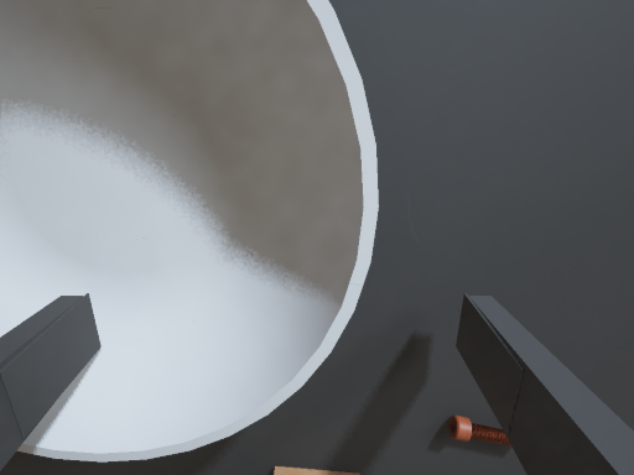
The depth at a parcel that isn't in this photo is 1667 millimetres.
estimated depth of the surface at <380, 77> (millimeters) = 100
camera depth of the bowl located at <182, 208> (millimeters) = 108
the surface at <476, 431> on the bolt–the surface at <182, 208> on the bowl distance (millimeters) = 122
